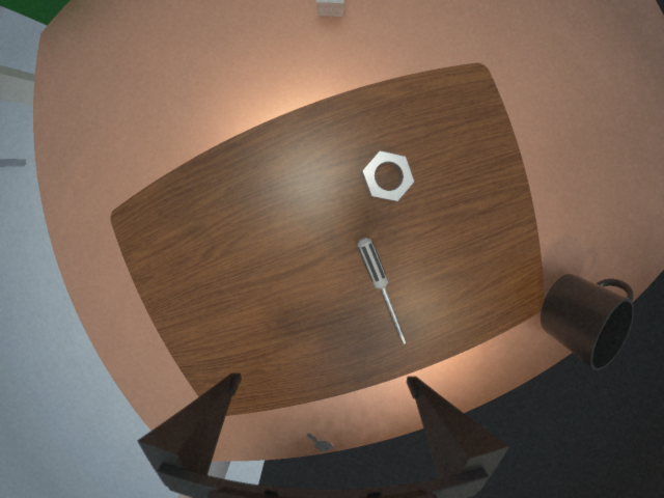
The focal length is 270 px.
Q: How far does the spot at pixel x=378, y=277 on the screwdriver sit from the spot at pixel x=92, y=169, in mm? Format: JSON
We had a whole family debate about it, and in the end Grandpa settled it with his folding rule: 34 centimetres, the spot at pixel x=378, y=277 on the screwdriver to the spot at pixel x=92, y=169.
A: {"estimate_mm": 340}
